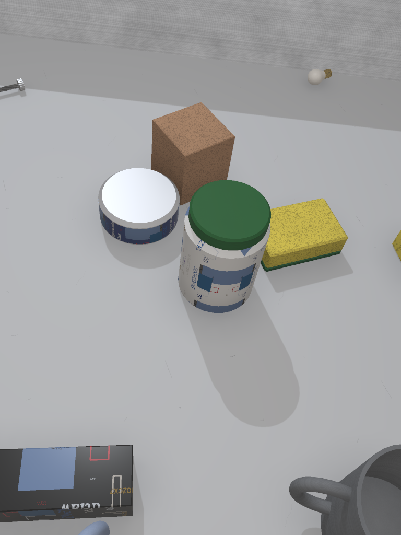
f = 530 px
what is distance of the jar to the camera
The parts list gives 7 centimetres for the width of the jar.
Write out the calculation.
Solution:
Actual size = 7.0 cm (from the question)
Endpoints: (182, 242), (264, 251)
Size in pixels = √((264 - 182)² + (251 - 242)²) = 82 px
Distance = focal length · actual size / size in pixels = 530 · 7.0 / 82 = 45.2 cm
